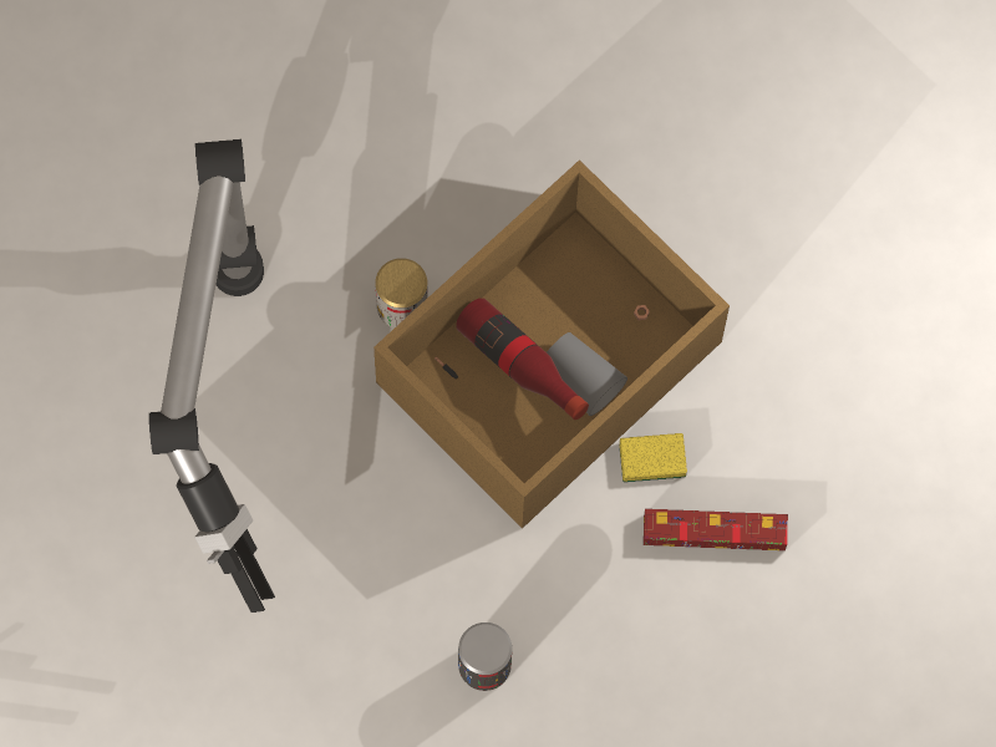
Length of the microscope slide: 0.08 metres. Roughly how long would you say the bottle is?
Approx. 0.24 metres
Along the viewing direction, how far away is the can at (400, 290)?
Approx. 5.51 metres
